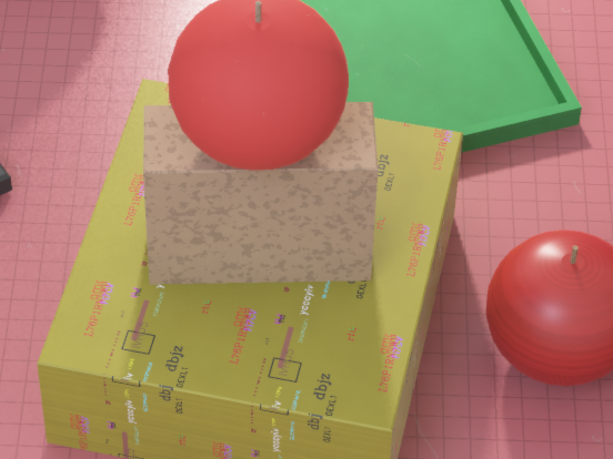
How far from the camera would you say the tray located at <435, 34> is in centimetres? 120.3 cm
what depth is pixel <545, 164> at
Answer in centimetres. 114.8 cm
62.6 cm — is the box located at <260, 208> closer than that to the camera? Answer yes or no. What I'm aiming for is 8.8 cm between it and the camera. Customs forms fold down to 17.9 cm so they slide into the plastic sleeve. no
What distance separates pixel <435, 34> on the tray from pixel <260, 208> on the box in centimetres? 26.6 cm
